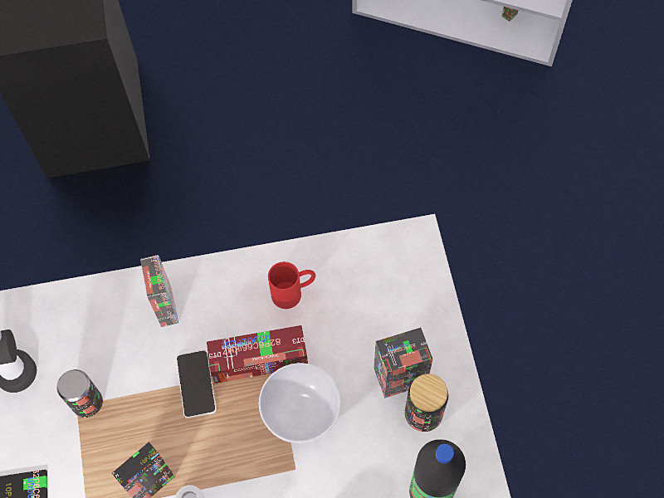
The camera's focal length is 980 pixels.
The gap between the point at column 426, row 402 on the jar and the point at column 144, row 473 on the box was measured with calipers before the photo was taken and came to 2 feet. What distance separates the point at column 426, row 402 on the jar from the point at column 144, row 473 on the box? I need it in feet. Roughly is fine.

2

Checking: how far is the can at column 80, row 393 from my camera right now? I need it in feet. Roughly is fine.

7

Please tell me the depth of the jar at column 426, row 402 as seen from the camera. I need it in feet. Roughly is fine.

7

